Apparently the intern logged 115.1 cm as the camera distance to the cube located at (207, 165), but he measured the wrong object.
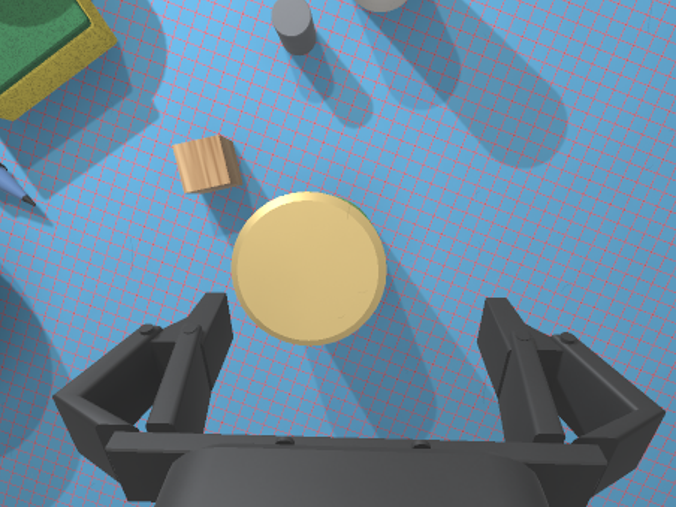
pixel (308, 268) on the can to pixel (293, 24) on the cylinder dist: 15.7 cm
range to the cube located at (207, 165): 27.5 cm
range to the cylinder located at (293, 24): 25.9 cm
